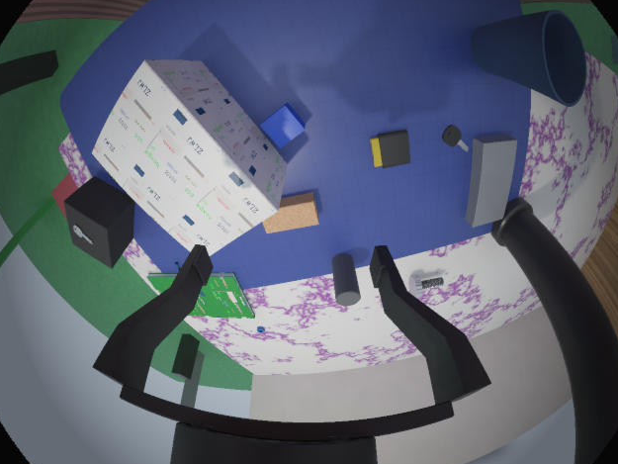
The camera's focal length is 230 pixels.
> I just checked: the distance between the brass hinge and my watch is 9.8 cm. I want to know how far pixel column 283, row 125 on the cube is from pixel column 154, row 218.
13.5 cm.
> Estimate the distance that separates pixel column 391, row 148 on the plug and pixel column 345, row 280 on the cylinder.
16.2 cm.
